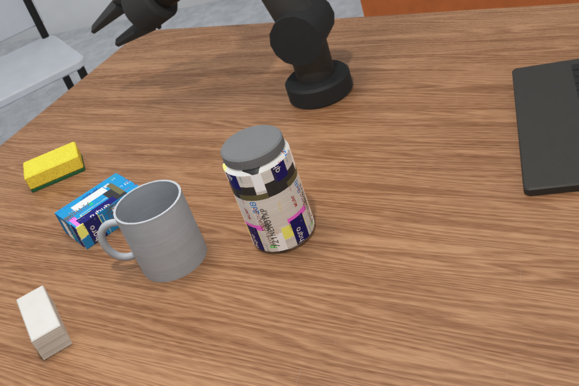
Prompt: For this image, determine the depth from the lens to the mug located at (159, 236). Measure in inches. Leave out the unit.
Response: 35.6

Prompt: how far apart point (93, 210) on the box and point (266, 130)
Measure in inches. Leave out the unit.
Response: 12.6

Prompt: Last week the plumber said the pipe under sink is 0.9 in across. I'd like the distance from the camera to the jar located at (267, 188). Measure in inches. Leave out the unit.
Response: 34.1

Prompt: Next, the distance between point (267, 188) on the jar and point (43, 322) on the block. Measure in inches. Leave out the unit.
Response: 12.3

